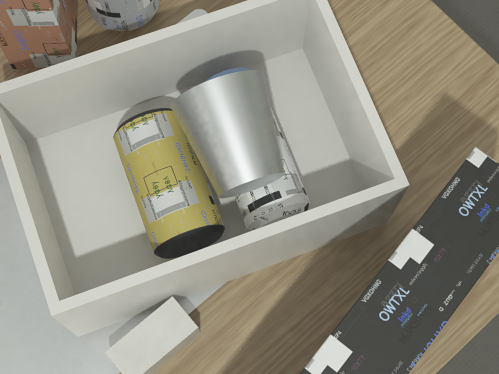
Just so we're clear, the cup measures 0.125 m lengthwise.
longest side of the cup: 0.125 m.
